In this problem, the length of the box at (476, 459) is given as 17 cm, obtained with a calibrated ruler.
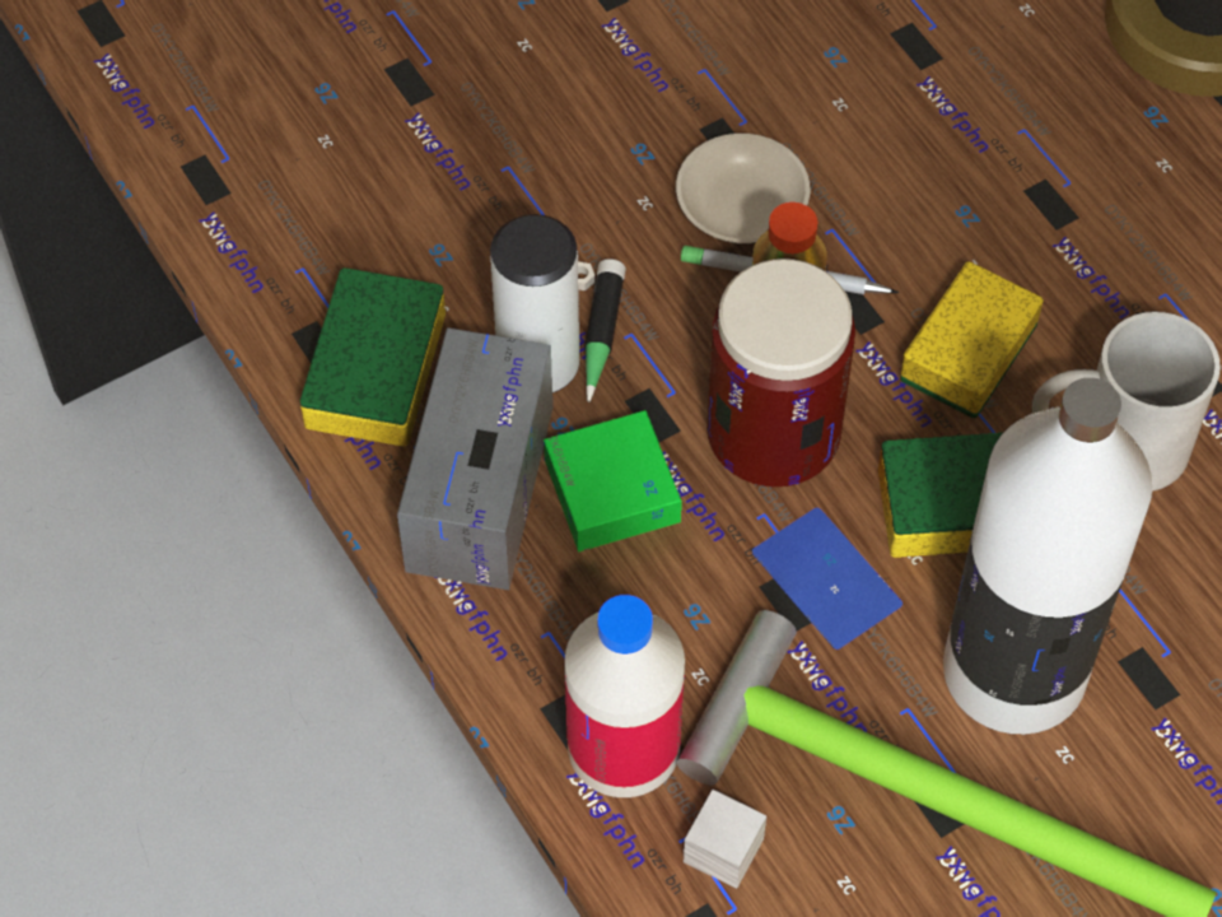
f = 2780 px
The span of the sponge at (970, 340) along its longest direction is 10 cm.
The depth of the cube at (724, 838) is 177 cm.
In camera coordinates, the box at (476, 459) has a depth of 186 cm.
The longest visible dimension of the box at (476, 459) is 17 cm.
